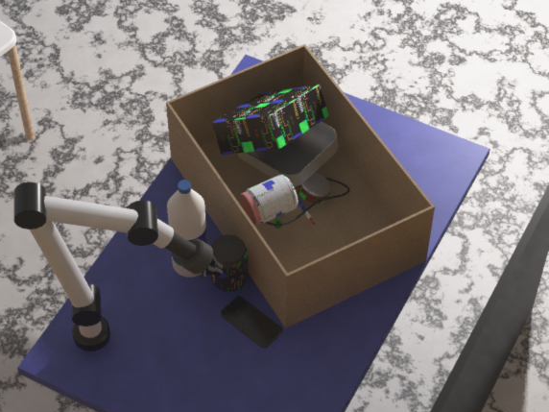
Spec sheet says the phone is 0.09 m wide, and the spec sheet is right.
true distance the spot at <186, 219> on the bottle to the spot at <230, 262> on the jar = 0.2 m
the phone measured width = 0.09 m
